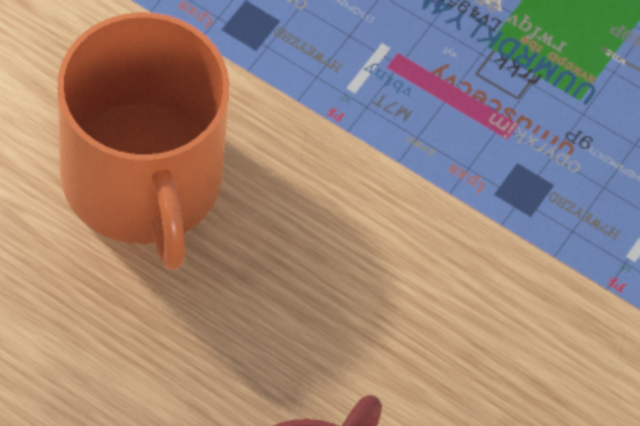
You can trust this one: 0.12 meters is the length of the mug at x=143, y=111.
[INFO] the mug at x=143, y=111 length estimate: 0.12 meters
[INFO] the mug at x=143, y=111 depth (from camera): 1.3 meters
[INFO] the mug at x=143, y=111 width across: 0.08 meters
